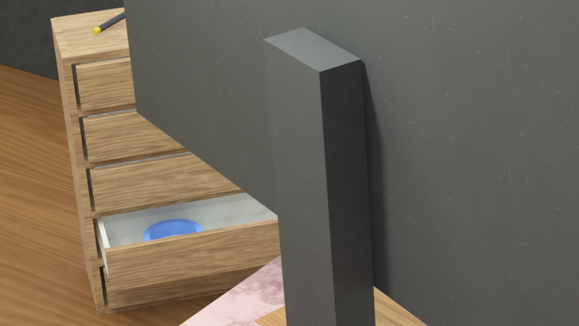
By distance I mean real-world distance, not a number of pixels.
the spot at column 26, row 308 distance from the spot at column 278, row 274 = 164.4 centimetres
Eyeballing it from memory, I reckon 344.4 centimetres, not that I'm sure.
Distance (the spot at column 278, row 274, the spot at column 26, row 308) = 164.4 centimetres
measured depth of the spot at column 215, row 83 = 102.2 centimetres
